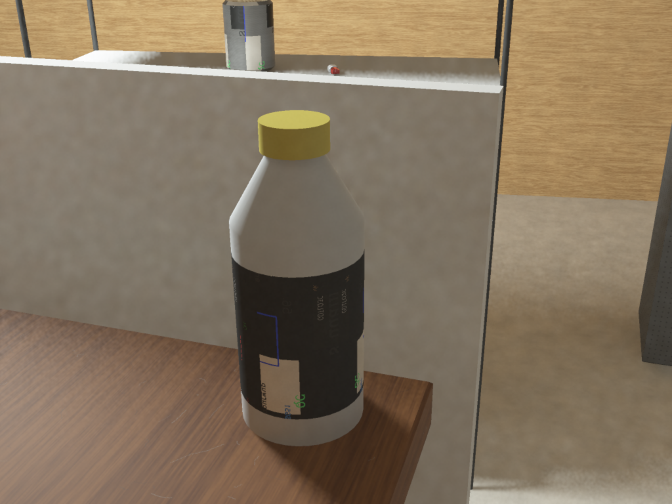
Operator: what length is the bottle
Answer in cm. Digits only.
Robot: 15.1
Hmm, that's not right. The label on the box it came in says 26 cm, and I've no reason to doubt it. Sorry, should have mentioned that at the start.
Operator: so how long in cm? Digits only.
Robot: 26
